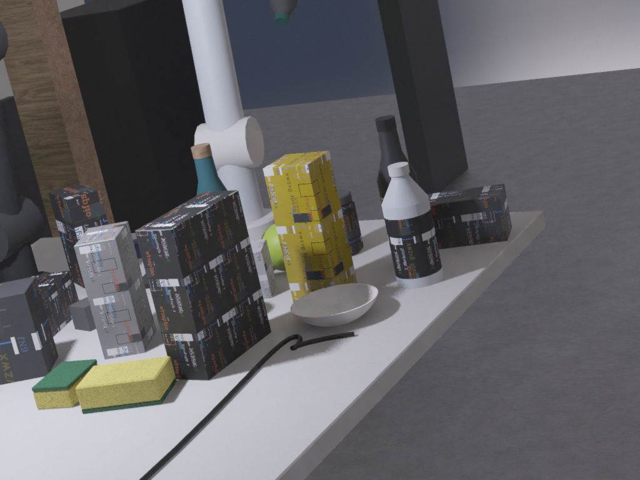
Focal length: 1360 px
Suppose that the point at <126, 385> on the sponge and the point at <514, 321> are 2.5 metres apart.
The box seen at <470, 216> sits 2.59 metres from the camera.
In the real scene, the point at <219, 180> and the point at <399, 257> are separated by 0.41 metres, point to point.
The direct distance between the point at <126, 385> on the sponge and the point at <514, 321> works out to 2.5 metres.
